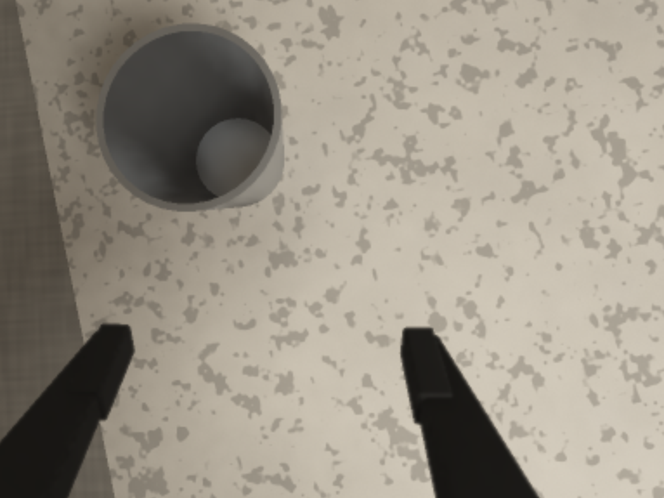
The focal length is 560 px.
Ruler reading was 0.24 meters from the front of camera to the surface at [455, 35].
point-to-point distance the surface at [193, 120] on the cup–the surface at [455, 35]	0.116 meters
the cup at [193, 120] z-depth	0.225 meters
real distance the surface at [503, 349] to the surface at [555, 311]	0.026 meters
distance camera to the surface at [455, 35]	0.24 meters
